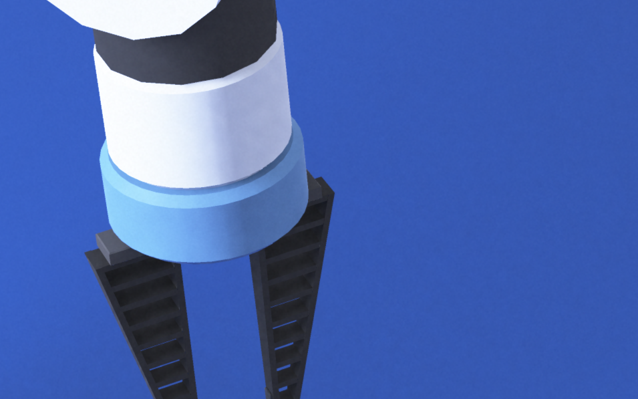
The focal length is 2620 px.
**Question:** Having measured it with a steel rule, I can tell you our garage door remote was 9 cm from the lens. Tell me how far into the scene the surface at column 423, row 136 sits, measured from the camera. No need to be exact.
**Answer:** 169 cm

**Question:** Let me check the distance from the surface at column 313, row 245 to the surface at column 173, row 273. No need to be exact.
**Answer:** 6 cm

